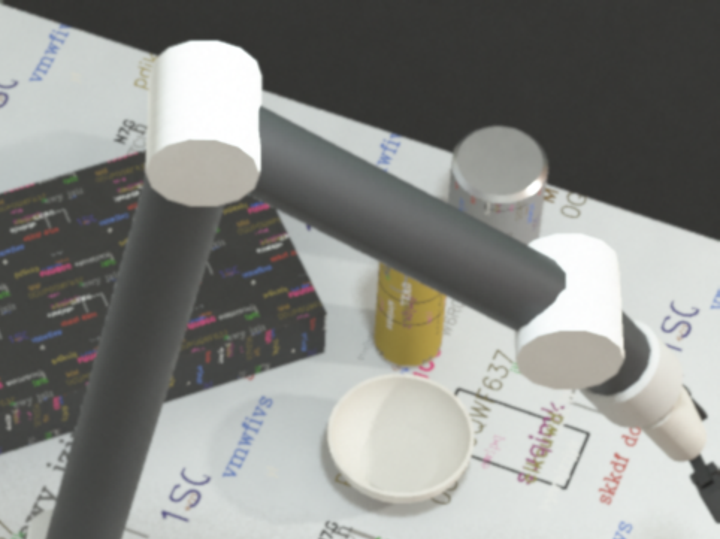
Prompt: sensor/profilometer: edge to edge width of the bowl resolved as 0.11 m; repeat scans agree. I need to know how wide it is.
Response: 0.11 m

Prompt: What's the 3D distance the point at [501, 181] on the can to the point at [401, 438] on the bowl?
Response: 0.21 m

